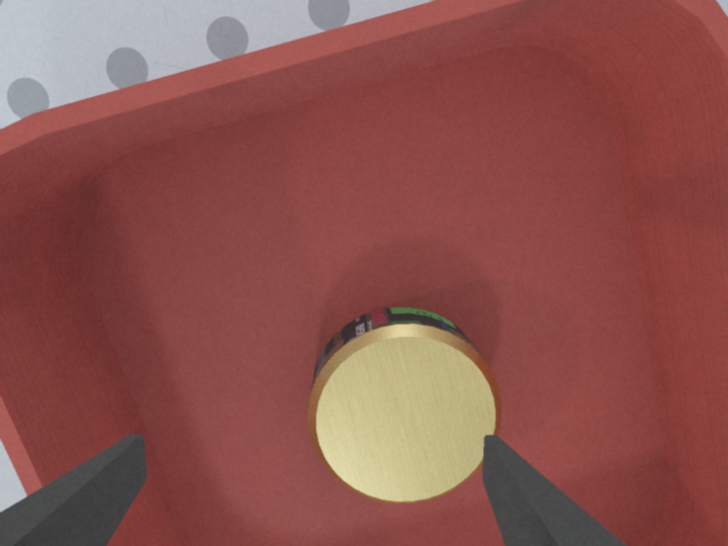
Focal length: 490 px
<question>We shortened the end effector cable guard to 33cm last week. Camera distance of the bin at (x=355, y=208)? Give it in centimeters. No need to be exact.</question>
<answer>22</answer>
